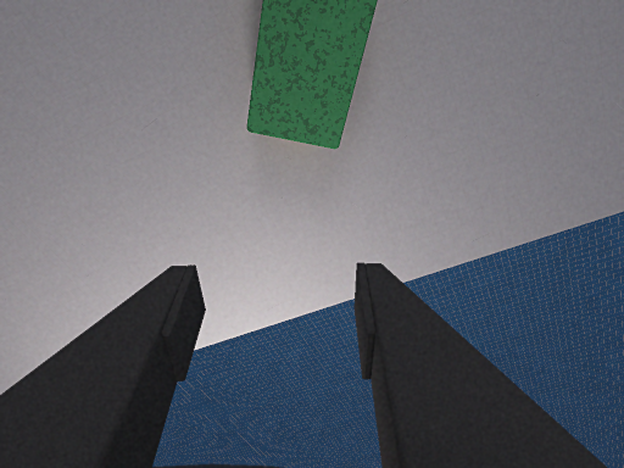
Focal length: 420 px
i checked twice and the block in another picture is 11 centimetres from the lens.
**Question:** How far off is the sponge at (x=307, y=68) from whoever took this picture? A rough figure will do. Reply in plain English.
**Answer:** 28 centimetres or so.

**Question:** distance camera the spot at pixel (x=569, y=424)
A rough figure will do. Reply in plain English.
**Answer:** Close to 205 centimetres.

